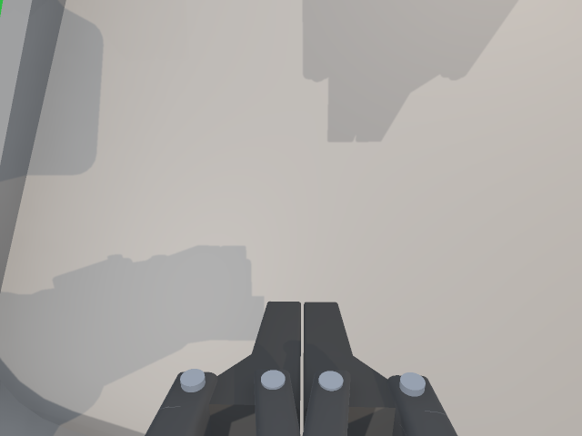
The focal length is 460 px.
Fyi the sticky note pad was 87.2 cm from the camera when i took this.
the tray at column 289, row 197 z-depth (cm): 16.3
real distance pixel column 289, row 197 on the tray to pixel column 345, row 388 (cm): 9
